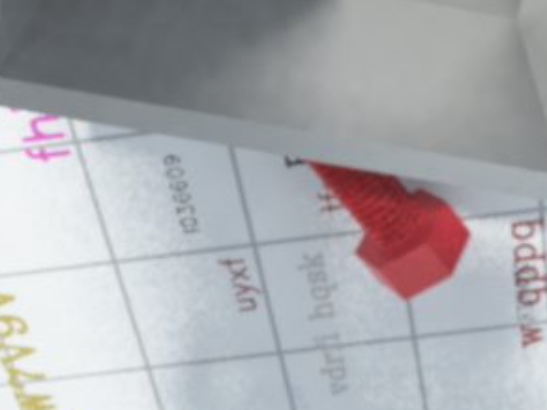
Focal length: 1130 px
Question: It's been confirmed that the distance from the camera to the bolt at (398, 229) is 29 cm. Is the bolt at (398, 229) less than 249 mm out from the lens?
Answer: Nope.

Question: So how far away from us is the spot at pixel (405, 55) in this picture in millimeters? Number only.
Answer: 247

